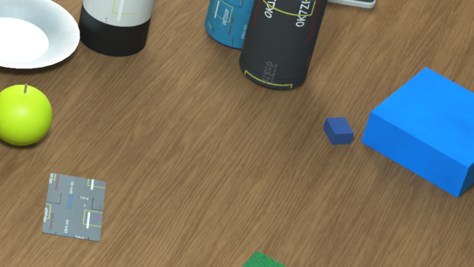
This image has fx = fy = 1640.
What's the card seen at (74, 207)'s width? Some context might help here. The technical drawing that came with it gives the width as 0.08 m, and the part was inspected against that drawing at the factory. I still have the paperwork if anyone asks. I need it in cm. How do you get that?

Actual size = 8.0 cm (as stated)
Answer: 8.0 cm
